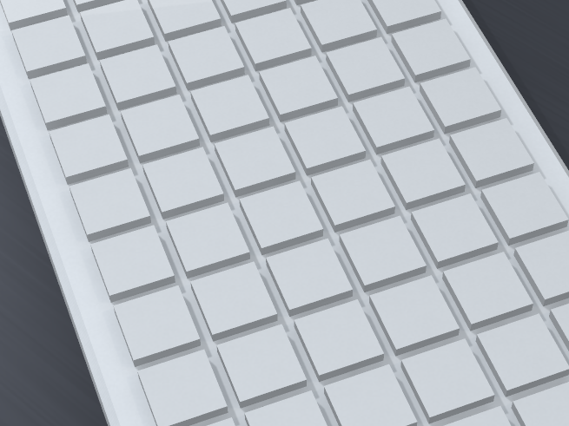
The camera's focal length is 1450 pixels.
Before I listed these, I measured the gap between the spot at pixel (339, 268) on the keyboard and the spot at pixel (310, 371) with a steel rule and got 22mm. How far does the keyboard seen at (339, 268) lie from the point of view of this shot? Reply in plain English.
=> The camera is 273mm from the keyboard seen at (339, 268).
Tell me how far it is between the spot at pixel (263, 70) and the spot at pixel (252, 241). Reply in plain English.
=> 42mm
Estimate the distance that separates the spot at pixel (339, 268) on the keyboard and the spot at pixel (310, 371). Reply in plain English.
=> It's 22mm, as stated.
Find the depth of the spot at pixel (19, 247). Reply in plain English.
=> That's 294mm.
